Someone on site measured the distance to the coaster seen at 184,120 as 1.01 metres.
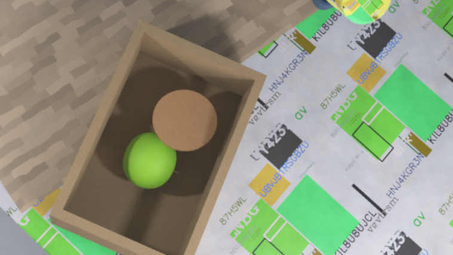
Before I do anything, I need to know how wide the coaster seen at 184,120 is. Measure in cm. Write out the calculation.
Distance from the camera = 101.0 cm (as stated)
Edges: (152, 120), (216, 120)
Size in the image = 216 - 152 = 64 px
Focal length ≈ 980 px
Real size = distance from the camera × size in the image / focal length = 101.0 × 64 / 980 = 6.6 cm
